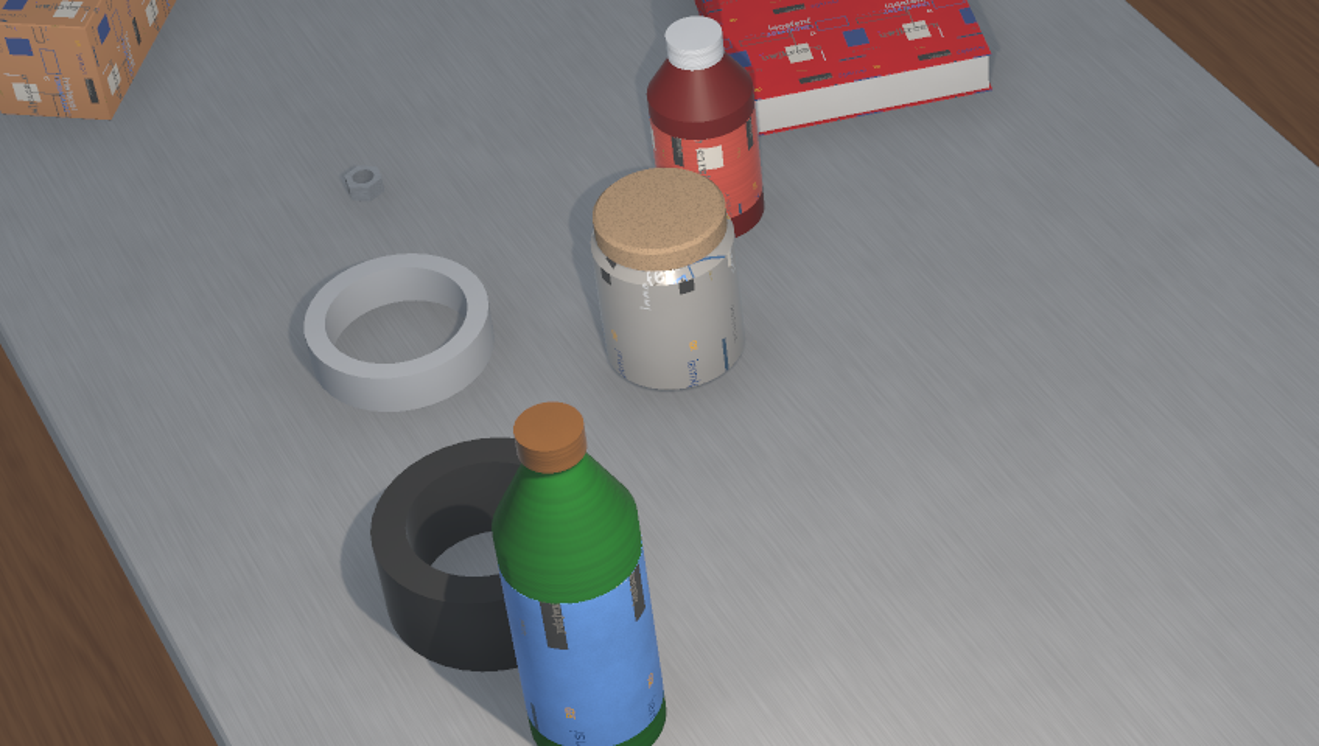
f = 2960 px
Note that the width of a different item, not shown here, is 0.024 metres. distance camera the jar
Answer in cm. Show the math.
Actual span ≈ 7.1 cm
Endpoints: (598, 286), (737, 271)
Apparent span = √((737 − 598)² + (286 − 271)²) = 140 px
Distance = focal length × actual span ÷ apparent span = 2960 × 7.1 ÷ 140 = 150.1 cm
